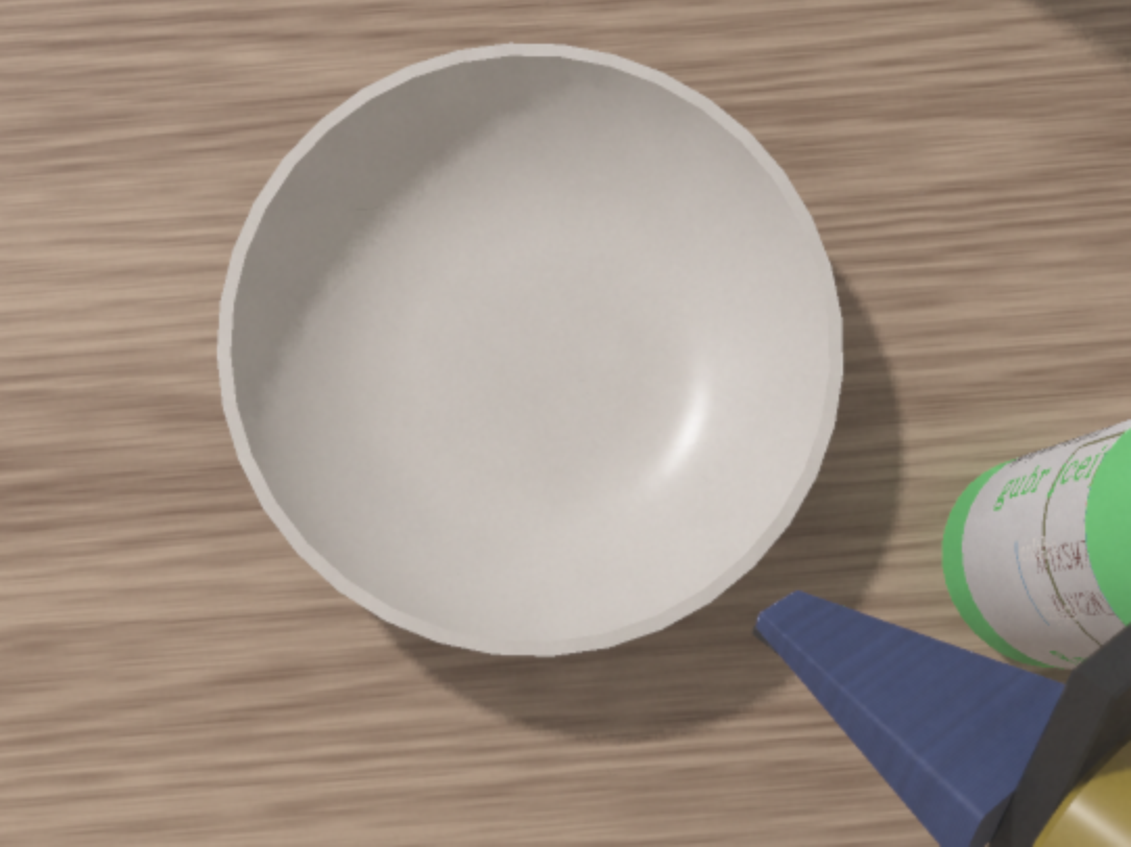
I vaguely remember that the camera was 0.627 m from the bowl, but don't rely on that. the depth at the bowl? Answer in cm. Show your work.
Physical size ≈ 13.7 cm
Opposite edges: (218, 349), (841, 349)
Size in pixels = 841 - 218 = 623 px
Focal length ≈ 1470 px
Depth = focal length · physical size / size in pixels = 1470 · 13.7 / 623 = 32.3 cm
